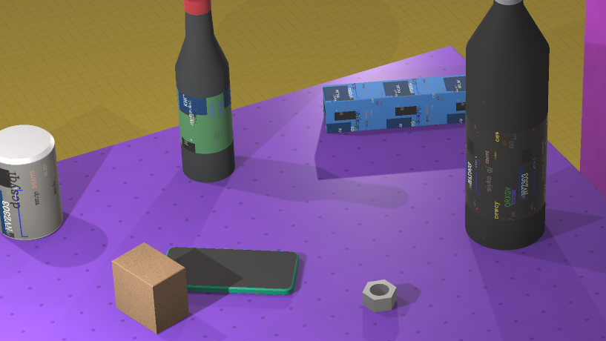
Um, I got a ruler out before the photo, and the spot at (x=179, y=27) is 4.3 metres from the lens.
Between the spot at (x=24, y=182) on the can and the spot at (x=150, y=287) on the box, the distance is 0.22 metres.
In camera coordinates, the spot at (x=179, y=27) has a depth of 4.3 metres.
